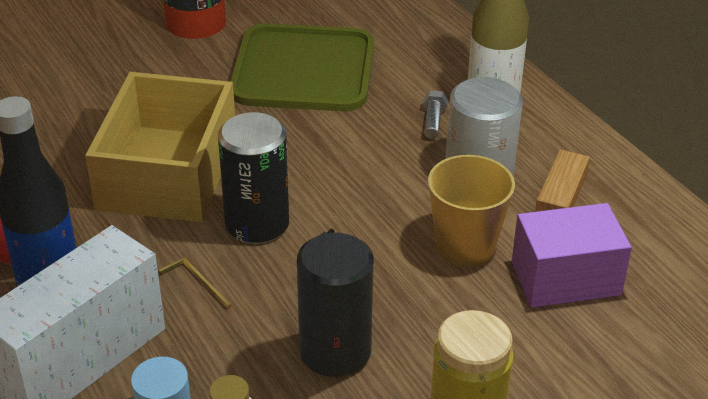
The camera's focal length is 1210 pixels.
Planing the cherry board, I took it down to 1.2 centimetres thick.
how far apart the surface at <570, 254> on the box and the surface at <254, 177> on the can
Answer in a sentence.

That's roughly 30.8 centimetres.

